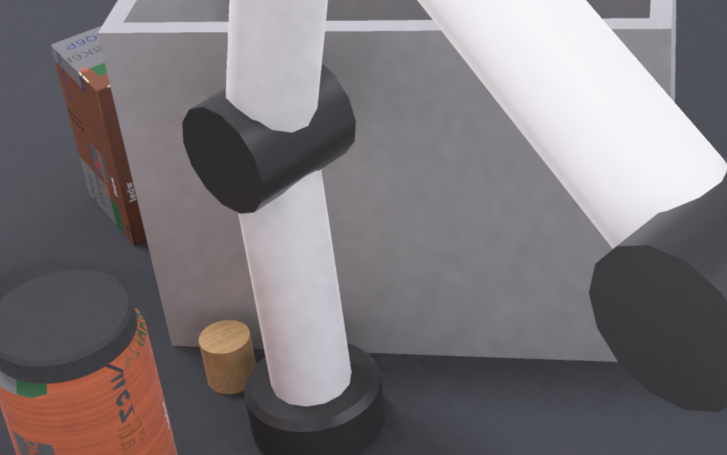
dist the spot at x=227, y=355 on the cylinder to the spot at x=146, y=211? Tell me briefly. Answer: Roughly 9.5 cm in a straight line.
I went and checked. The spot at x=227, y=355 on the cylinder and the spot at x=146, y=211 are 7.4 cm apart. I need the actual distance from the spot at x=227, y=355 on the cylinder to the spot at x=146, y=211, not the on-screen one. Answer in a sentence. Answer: It comes to 7.4 cm.
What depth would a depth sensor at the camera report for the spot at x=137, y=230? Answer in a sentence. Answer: That's 80.7 cm.
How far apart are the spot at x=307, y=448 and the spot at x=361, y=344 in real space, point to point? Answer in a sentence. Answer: I get 7.9 cm.
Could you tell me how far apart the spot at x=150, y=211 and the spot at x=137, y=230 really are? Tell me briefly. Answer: 11.5 cm
